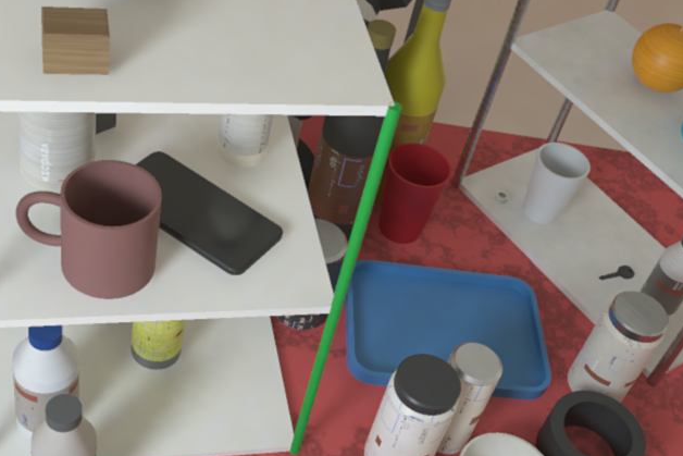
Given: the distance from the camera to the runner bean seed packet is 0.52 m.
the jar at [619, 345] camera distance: 1.09 m
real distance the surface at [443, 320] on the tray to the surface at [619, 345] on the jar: 0.22 m
